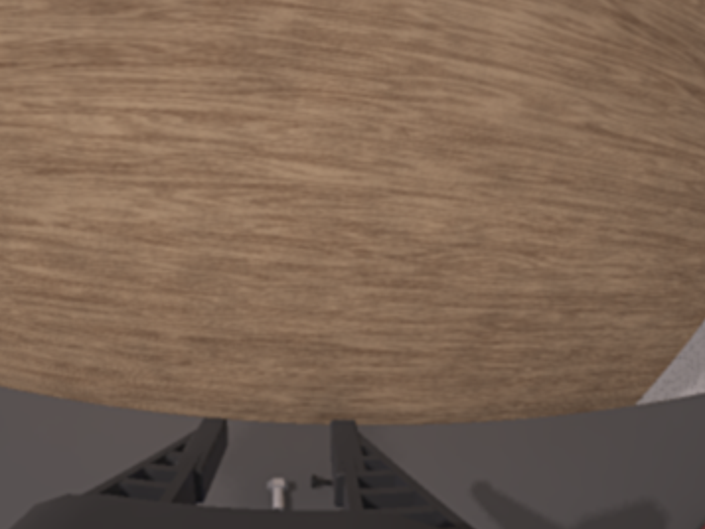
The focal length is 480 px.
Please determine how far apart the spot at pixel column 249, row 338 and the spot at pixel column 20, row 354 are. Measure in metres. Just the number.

0.344

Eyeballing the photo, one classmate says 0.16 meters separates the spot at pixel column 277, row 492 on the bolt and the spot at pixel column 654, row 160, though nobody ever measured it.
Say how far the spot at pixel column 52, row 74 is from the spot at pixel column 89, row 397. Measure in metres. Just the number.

0.496

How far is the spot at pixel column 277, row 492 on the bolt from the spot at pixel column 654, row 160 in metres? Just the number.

0.514

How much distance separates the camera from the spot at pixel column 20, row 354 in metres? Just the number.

0.558

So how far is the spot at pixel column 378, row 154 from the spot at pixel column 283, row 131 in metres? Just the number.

0.09

